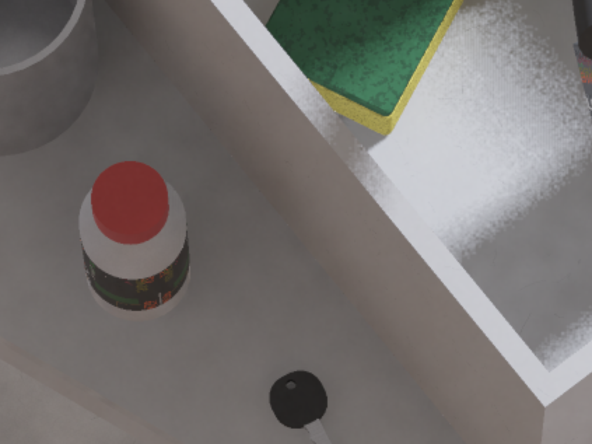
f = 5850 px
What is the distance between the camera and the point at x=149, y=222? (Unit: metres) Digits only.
2.27

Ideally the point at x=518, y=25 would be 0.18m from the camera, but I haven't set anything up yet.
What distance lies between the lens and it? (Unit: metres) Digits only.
2.39

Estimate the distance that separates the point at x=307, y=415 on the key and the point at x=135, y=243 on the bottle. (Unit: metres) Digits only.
0.11

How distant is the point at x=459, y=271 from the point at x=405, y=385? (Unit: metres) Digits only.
0.17

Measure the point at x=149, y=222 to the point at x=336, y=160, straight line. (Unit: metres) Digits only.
0.1

